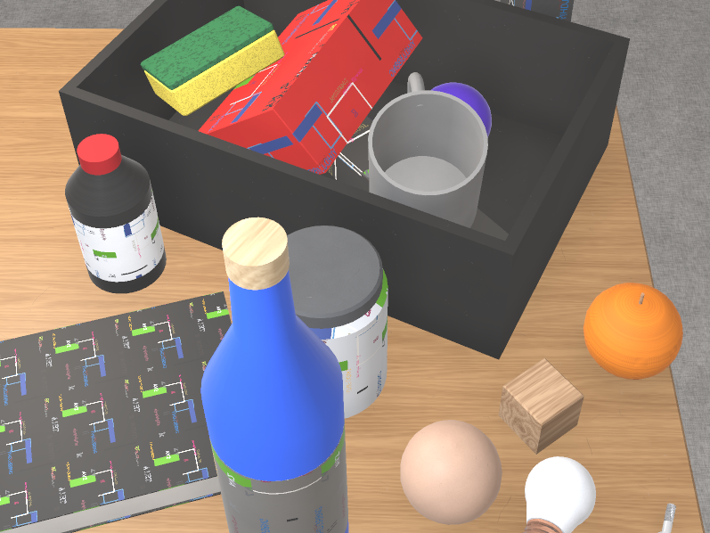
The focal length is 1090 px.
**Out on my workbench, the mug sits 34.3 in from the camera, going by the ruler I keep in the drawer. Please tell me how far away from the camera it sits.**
34.3 in

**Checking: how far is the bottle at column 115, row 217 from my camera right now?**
31.6 in

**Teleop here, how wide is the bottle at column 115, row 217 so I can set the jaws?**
2.4 in

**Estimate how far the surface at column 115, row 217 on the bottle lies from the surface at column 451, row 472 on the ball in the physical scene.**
12.2 in

